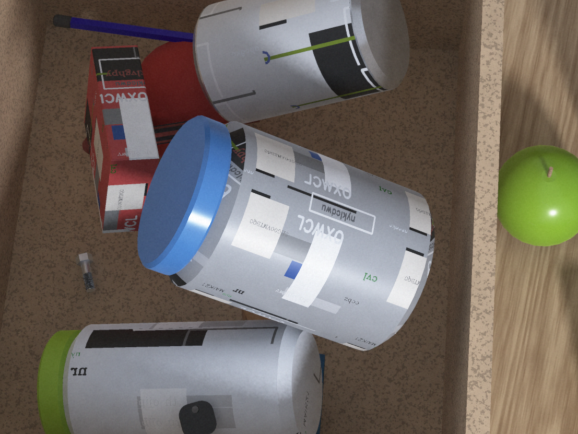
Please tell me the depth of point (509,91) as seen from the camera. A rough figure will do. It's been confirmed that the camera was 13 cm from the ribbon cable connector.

Approx. 120 cm

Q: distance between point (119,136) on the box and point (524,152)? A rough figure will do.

Approx. 26 cm

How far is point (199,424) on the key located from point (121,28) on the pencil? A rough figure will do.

Approx. 31 cm

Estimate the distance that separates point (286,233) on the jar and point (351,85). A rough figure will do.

Approx. 17 cm

